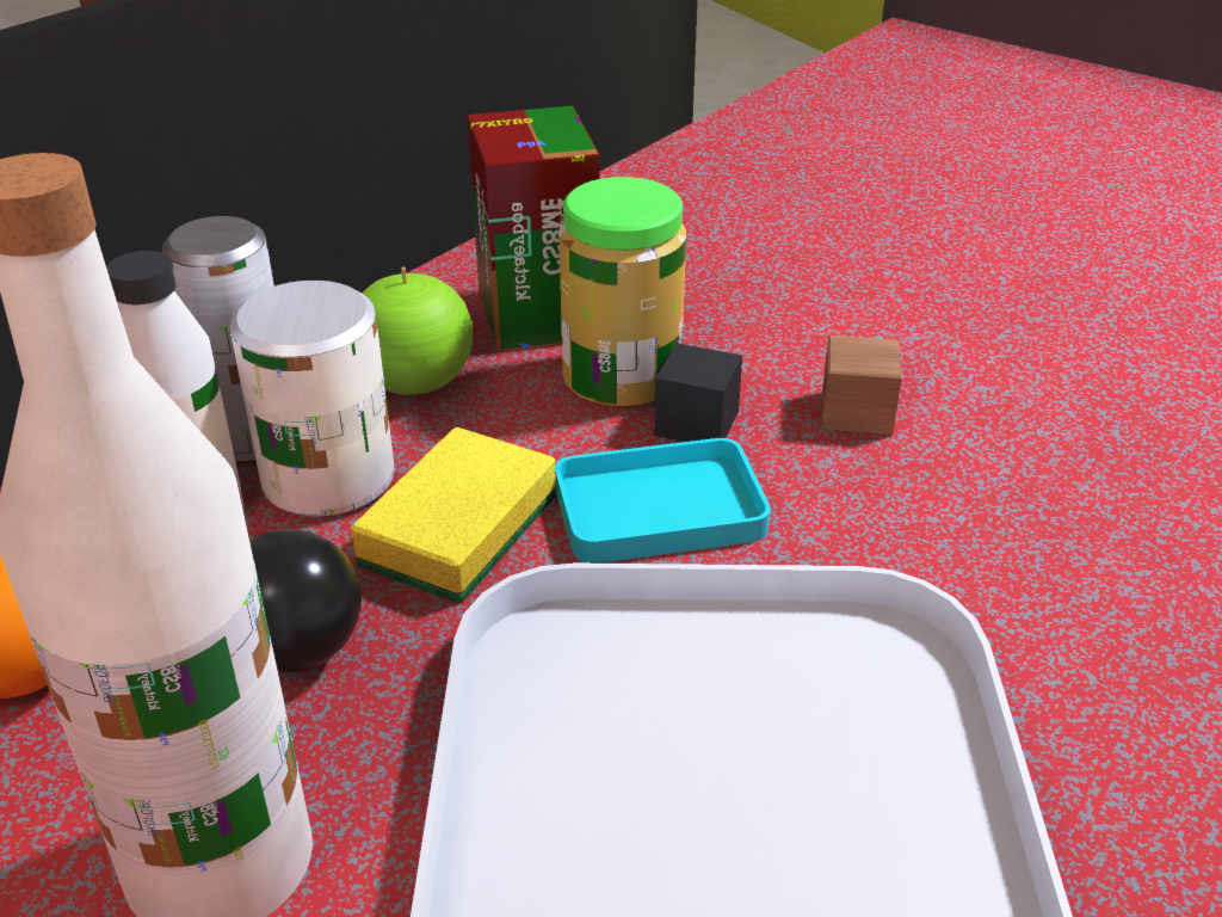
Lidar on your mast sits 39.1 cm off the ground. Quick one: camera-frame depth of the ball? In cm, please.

58.7

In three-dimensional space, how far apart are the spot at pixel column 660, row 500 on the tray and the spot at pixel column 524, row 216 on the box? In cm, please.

20.3

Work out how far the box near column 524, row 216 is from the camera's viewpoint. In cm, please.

80.1

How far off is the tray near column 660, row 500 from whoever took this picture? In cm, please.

72.5

